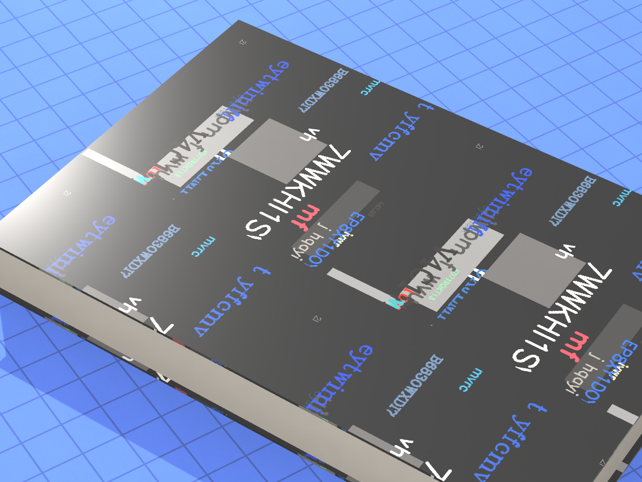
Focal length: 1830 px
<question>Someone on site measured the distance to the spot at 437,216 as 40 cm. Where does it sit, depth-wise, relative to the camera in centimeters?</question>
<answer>40 cm</answer>
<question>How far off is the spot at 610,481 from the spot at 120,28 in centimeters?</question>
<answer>18.3 cm</answer>
